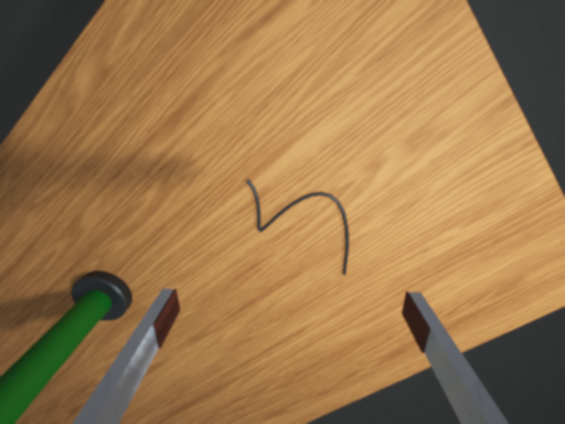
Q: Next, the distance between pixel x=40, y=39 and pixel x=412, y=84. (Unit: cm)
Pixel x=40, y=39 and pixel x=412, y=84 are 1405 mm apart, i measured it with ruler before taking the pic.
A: 140.5 cm
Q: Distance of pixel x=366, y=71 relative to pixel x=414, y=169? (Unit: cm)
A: 13.6 cm
